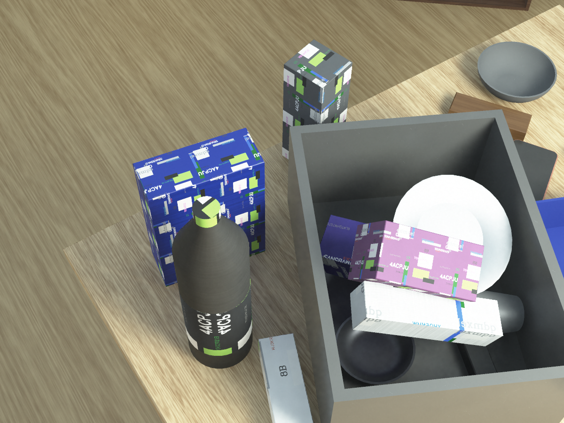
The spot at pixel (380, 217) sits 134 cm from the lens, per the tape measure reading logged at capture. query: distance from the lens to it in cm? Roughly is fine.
Based on your figure, 134 cm.
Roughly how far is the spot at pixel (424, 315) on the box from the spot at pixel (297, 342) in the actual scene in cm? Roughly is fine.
Straight line: 24 cm.
